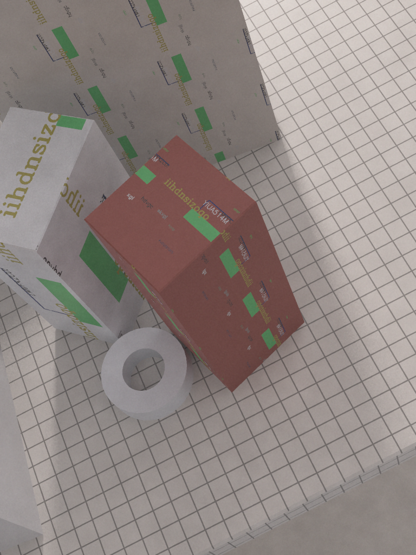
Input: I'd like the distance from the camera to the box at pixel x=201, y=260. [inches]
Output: 18.9
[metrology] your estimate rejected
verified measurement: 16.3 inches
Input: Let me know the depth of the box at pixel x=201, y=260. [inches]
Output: 16.3
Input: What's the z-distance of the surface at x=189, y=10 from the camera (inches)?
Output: 19.1
